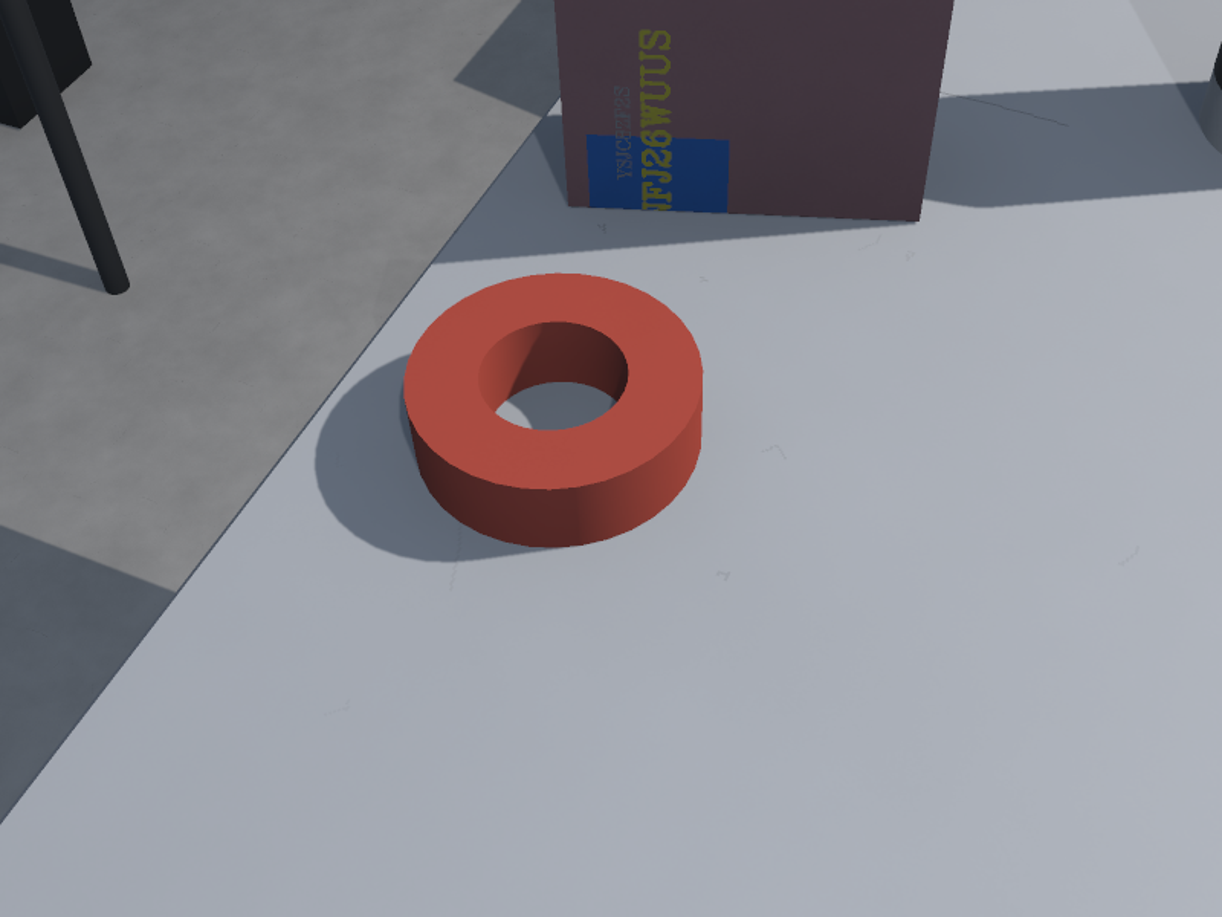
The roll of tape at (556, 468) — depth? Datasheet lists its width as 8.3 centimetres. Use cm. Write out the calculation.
True span = 8.3 cm (your figure)
Endpoints: (407, 411), (701, 411)
Span in pixels = 701 - 407 = 294 px
Focal length ≈ 1510 px
Distance = focal length · true span / span in pixels = 1510 · 8.3 / 294 = 42.6 cm
